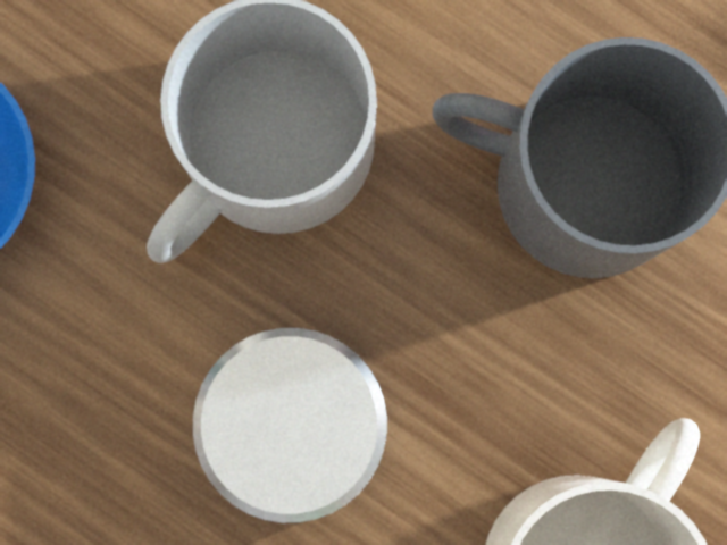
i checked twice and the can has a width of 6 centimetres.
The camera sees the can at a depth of 45.5 centimetres.
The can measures 6 centimetres across.
